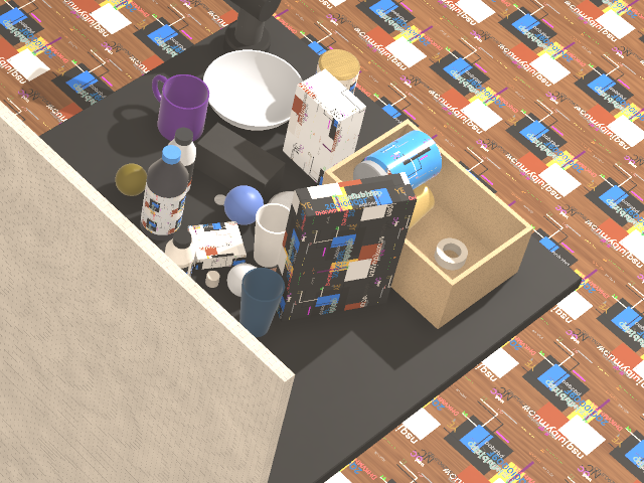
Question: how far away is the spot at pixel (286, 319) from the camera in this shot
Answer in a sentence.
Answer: It's roughly 3.57 meters from the lens.

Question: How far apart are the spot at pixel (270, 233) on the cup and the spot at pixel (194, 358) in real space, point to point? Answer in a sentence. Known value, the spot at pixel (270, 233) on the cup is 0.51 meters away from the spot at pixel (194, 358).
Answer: The stated value is 0.51 meters.

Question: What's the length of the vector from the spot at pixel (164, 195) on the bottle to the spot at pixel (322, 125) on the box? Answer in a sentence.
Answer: I get 0.33 meters.

